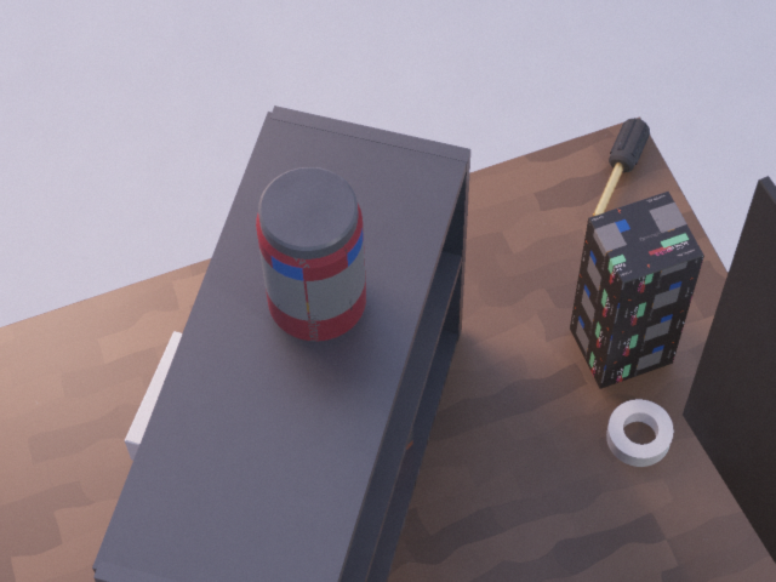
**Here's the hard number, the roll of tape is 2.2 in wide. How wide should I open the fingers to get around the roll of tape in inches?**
Width-wise, the roll of tape comes in at 2.2 in.

